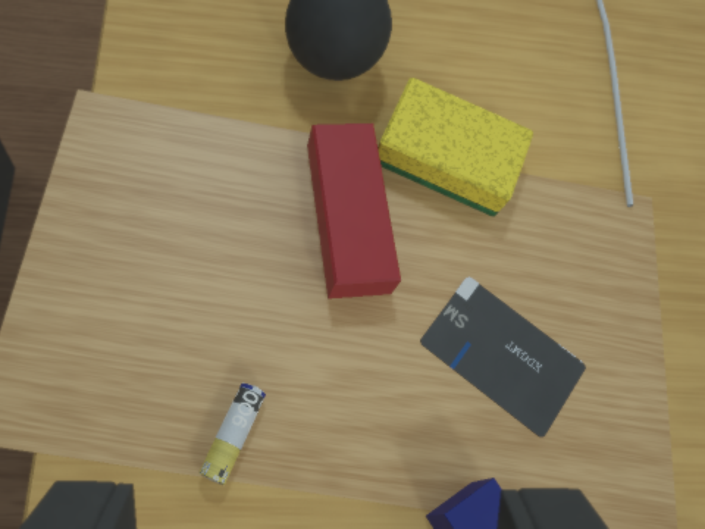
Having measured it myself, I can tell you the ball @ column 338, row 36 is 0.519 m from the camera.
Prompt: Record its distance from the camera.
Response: 0.519 m

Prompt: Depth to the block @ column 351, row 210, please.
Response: 0.506 m

